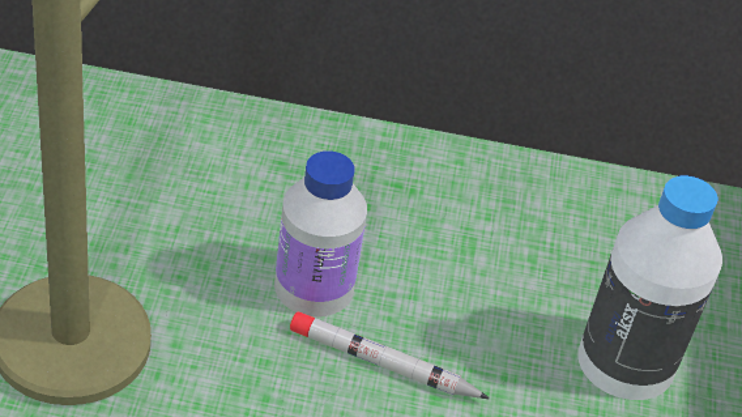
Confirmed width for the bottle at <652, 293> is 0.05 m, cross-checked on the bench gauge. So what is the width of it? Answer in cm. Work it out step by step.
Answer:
Physical span = 5.0 cm (your figure)
There's nothing to calculate: the width is 5.0 cm.
